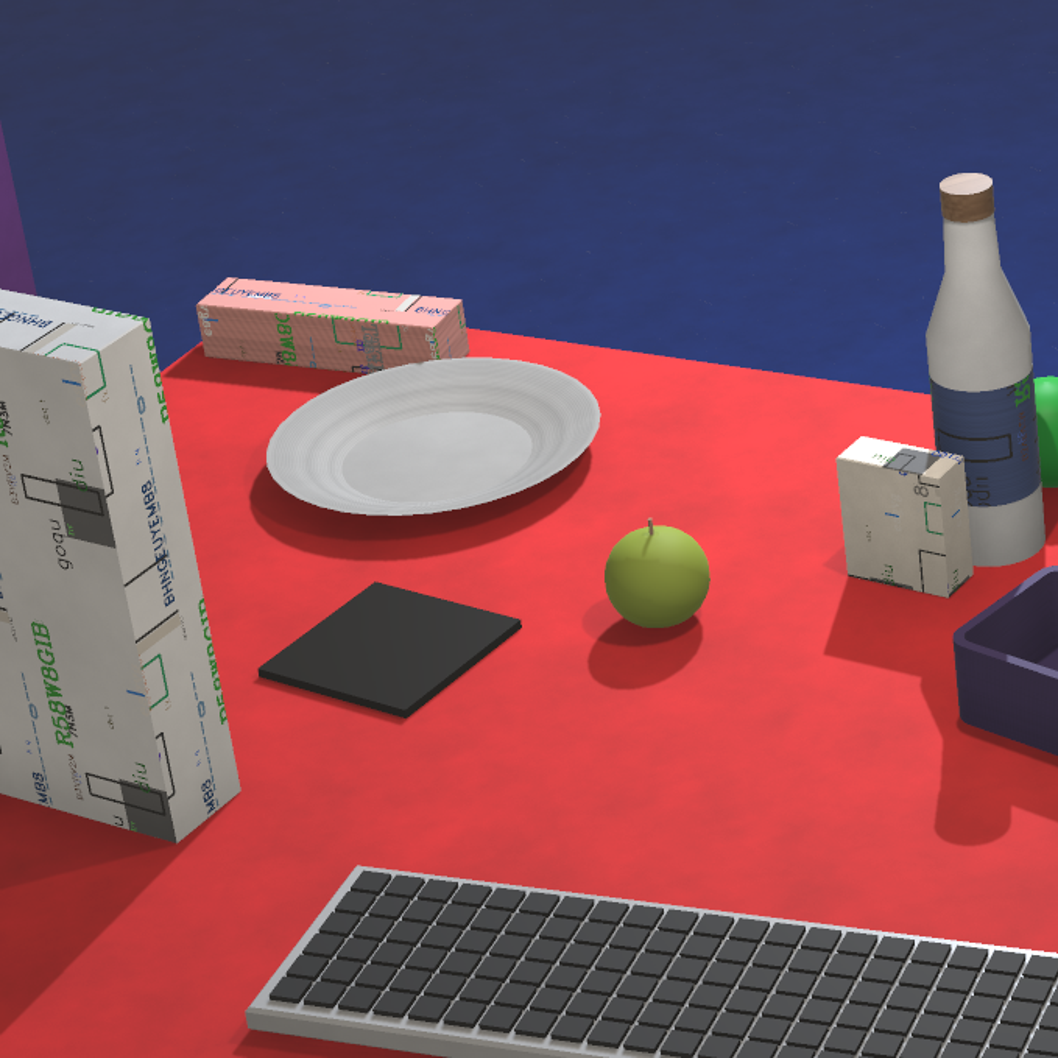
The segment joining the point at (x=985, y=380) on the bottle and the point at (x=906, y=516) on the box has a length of 0.09 metres.
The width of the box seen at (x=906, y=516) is 0.07 metres.
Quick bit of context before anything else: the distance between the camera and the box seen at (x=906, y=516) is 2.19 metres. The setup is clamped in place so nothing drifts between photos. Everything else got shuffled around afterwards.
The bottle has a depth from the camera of 2.17 metres.
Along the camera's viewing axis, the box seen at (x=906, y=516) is 2.19 metres out.
